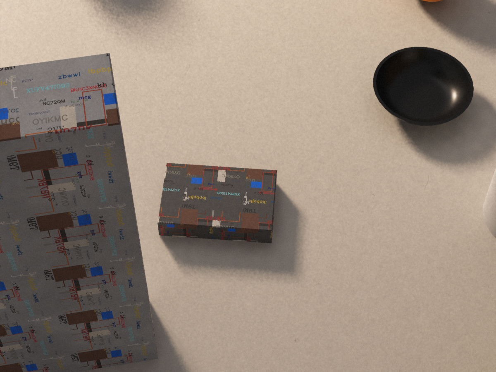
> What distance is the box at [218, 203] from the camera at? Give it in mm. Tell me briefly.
Approximately 934 millimeters.
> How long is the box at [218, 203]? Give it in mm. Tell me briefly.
That's around 100 millimeters.
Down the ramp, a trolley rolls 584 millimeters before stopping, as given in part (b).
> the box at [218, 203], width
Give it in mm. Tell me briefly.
Just about 67 millimeters.
